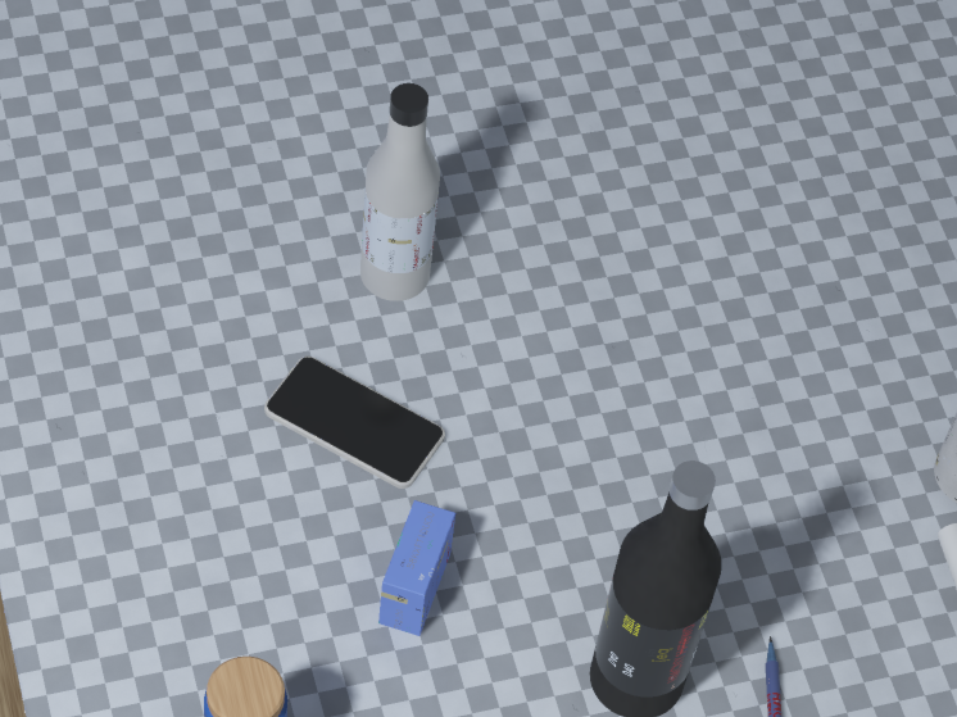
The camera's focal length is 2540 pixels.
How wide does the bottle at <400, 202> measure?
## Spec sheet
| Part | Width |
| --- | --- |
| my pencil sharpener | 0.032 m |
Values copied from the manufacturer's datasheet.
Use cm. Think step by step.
Distance from the camera ≈ 205.5 cm
Edge pixels: (366, 189), (438, 194)
Size in the image = √((438 − 366)² + (194 − 189)²) = 72 px
Actual size = distance from the camera × size in the image / focal length = 205.5 × 72 / 2540 = 5.8 cm
